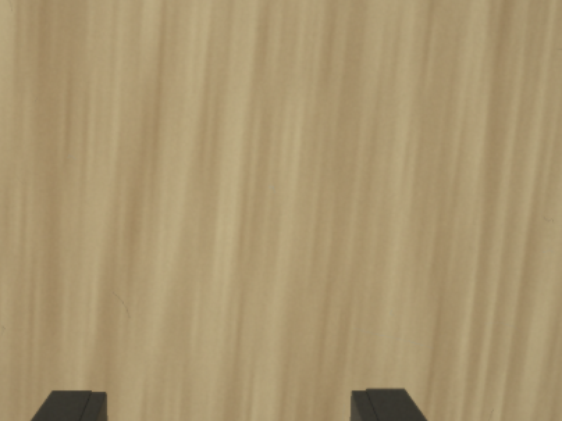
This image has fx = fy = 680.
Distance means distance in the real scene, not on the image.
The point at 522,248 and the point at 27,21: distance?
About 15.2 cm
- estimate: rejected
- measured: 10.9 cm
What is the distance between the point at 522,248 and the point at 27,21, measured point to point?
10.9 cm
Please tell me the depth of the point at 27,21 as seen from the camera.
About 12.8 cm
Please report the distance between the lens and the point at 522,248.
About 14.3 cm
